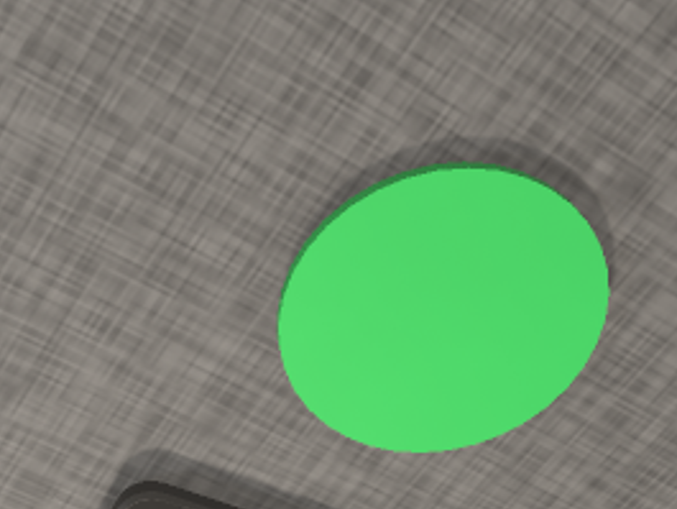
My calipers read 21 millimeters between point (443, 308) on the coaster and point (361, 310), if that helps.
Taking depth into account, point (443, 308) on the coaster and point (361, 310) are 21 millimeters apart.
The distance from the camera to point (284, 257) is 321 millimeters.
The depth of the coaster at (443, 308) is 332 millimeters.
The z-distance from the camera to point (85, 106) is 293 millimeters.
